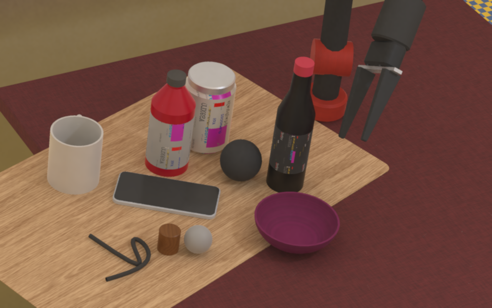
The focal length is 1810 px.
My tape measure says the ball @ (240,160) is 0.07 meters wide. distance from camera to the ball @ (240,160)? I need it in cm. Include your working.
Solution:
Real size ≈ 7.0 cm (given)
Endpoints: (220, 160), (261, 160)
Apparent size = 261 − 220 = 41 px
Distance from the camera = focal length × real size / apparent size = 1810 × 7.0 / 41 = 309.0 cm
